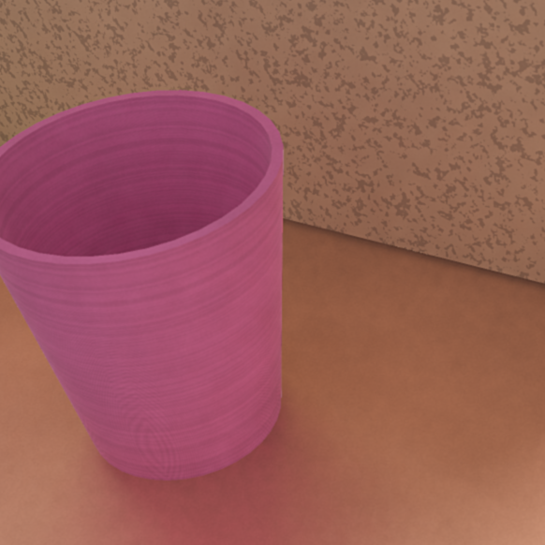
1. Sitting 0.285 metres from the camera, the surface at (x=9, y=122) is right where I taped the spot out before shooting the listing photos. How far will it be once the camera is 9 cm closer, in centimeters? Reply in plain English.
That would be 19.5 cm.
